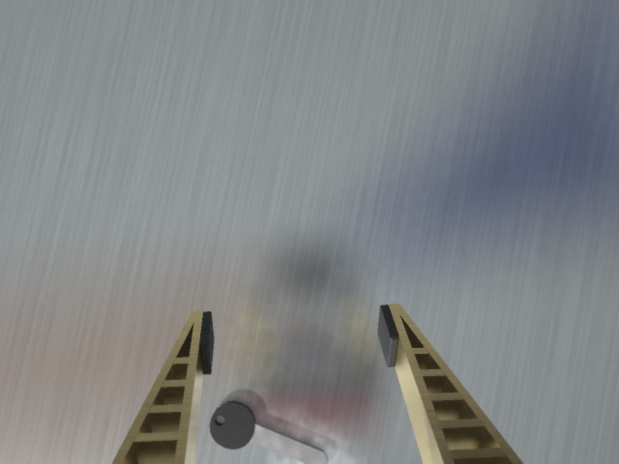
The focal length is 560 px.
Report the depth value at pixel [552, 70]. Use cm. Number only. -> 24.4
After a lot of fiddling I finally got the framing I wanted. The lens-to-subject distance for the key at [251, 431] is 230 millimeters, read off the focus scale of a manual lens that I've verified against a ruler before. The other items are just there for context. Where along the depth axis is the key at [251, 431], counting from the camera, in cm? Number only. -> 23
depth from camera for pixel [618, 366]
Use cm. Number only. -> 23.6
